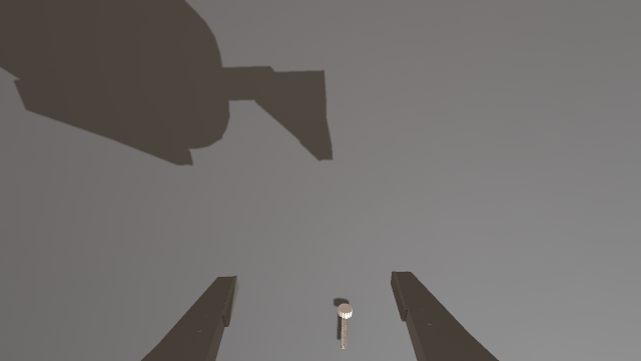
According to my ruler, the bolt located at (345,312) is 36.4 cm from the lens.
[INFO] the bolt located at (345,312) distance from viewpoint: 36.4 cm
